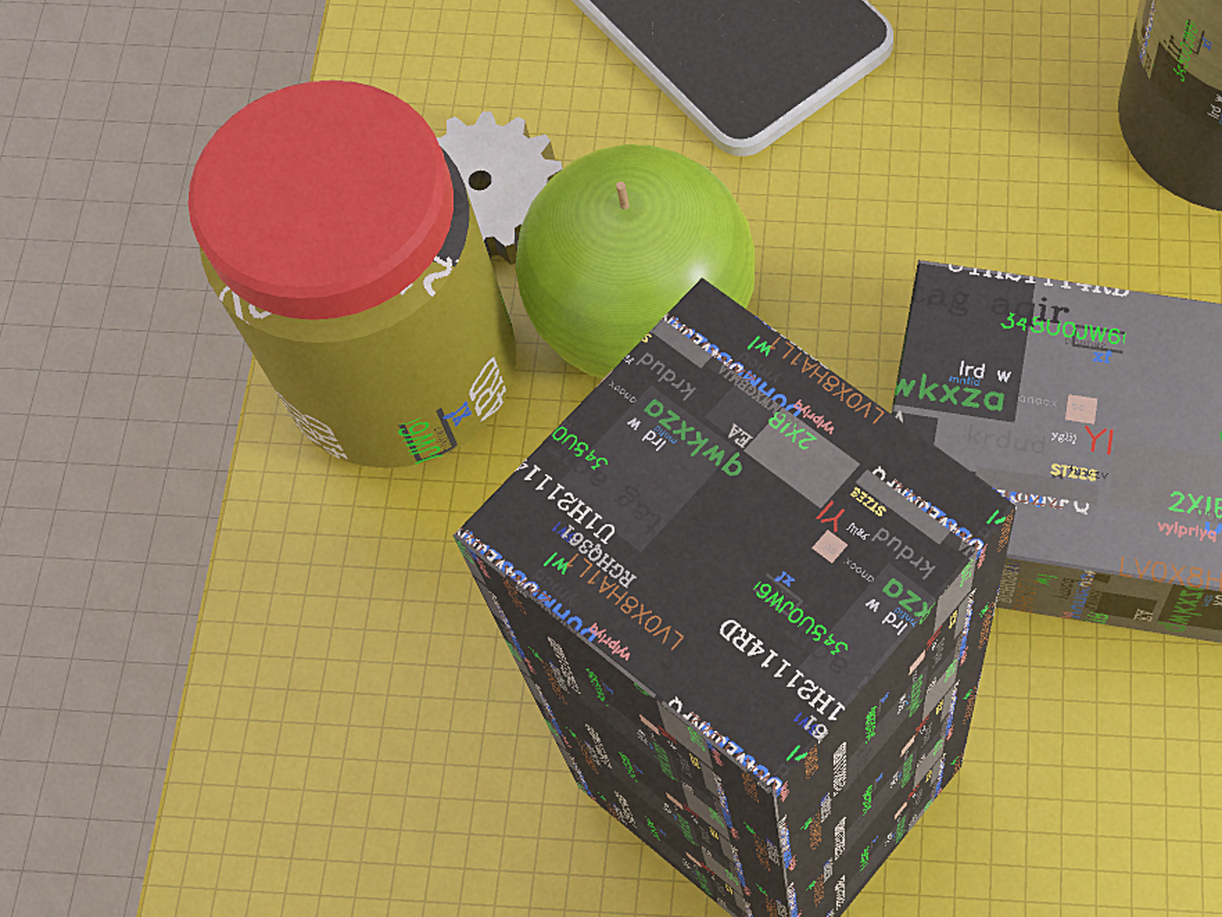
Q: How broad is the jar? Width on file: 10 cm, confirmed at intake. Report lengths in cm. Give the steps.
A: Physical span ≈ 10.0 cm (your figure)
There's nothing to calculate: the width is 10.0 cm.
